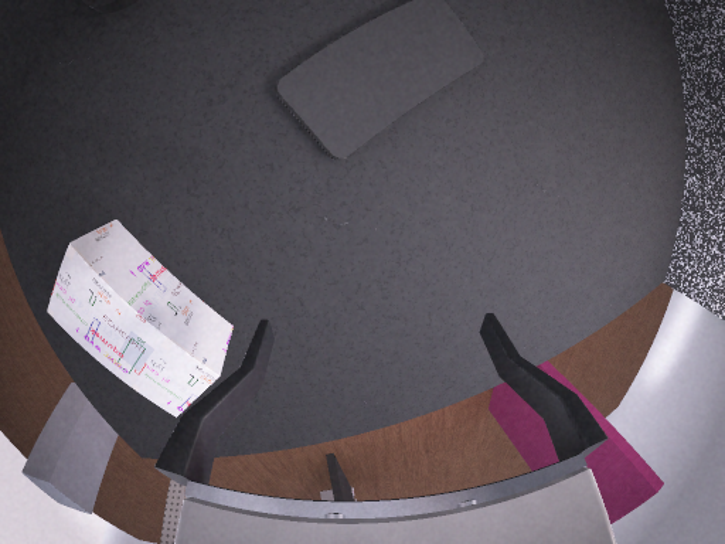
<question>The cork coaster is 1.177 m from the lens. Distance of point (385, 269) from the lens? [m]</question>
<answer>0.236</answer>
